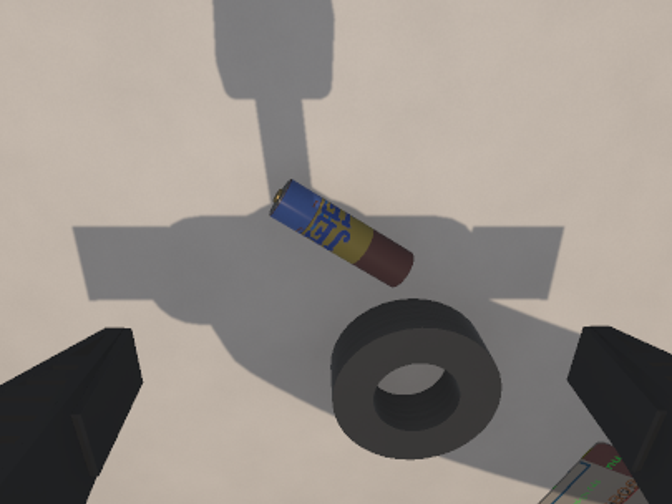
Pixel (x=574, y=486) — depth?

219 mm

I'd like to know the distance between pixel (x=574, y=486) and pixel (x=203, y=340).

185 mm

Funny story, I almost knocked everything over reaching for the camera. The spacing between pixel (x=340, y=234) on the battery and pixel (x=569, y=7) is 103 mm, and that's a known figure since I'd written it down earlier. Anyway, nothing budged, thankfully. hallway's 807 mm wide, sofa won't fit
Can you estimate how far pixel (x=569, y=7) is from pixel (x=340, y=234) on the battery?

103 mm

